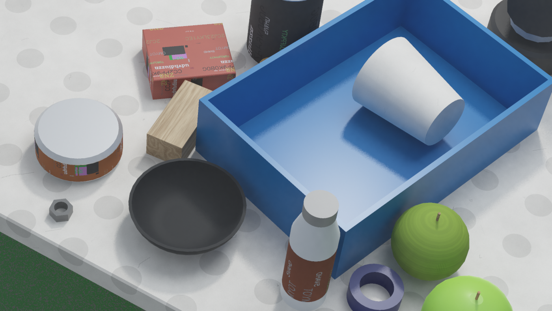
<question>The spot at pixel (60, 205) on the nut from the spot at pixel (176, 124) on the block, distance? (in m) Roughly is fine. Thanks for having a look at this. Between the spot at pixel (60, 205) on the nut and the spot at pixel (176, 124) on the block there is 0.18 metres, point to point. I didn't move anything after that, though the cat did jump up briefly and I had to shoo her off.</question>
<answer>0.18 metres</answer>
